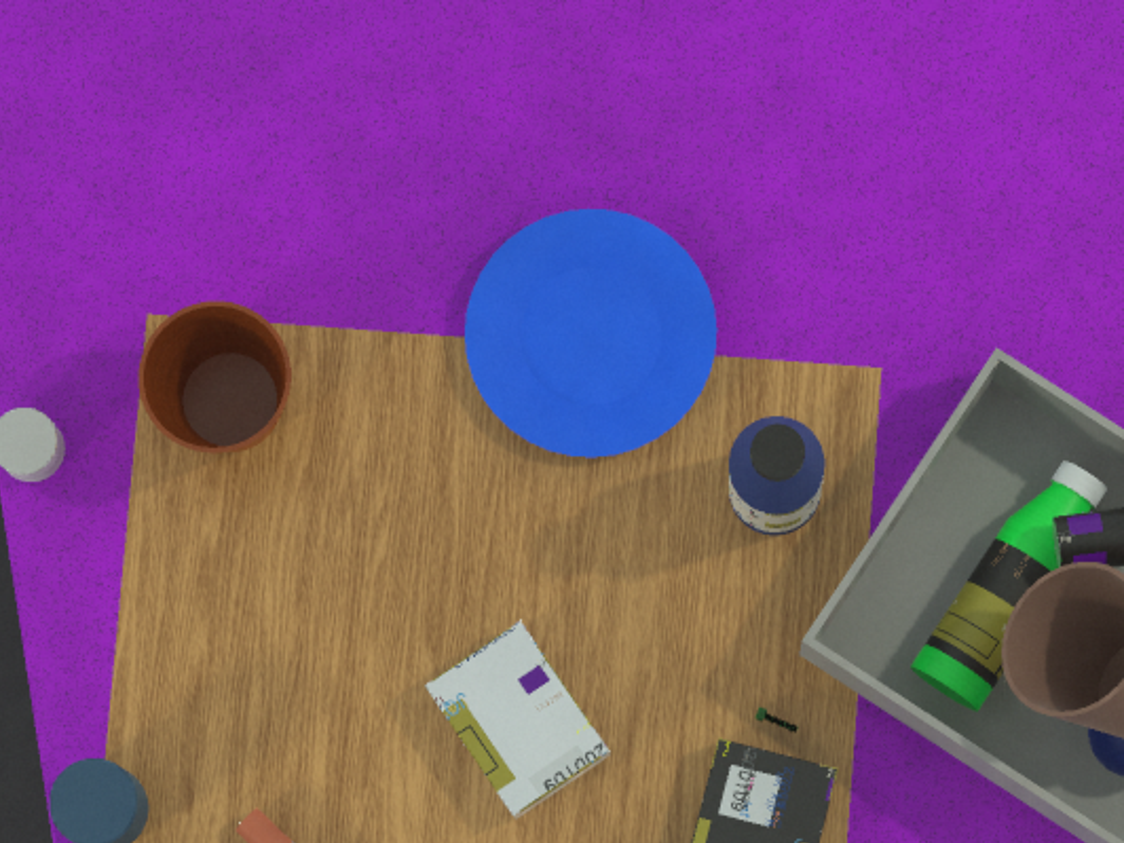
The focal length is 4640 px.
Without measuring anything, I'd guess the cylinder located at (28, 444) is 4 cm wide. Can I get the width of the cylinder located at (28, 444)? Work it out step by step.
Depth ≈ 269.1 cm
Opposite edges: (0, 417), (54, 471)
Size in pixels = √((54 − 0)² + (471 − 417)²) = 76 px
Actual size = depth × size in pixels / focal length = 269.1 × 76 / 4640 = 4.4 cm
